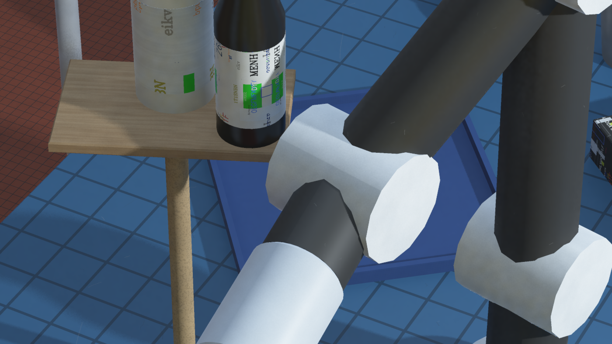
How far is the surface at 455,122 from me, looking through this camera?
132 centimetres, roughly.
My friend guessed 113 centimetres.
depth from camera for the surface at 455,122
132 centimetres.
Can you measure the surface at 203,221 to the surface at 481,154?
Approximately 22 centimetres.
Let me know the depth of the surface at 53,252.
It's about 168 centimetres away.
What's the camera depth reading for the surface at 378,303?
Its depth is about 163 centimetres.
